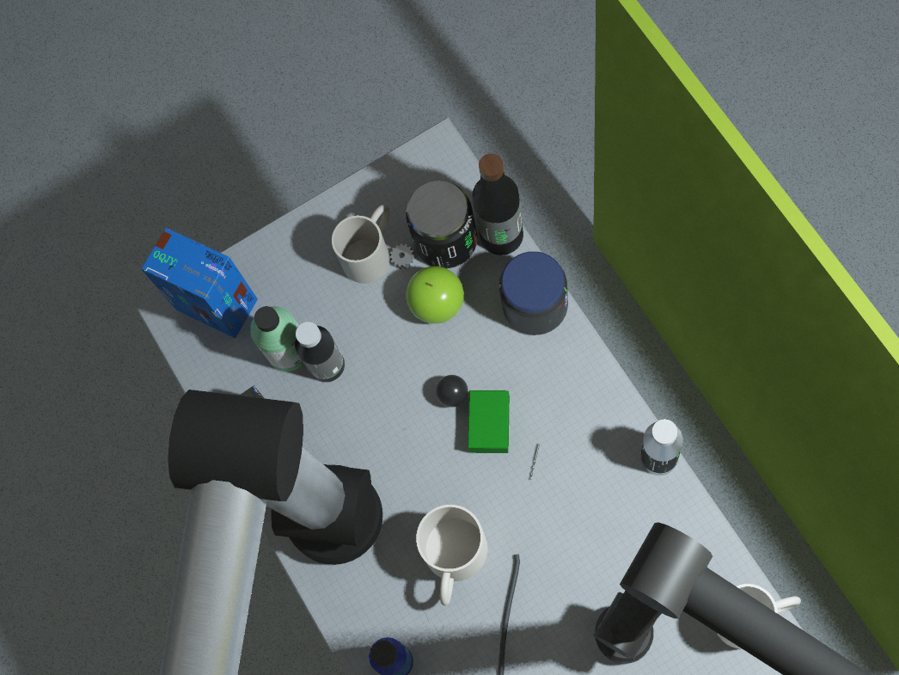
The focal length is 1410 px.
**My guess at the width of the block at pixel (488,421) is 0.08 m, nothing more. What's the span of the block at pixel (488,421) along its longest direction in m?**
0.08 m

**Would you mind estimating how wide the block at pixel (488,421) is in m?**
0.05 m

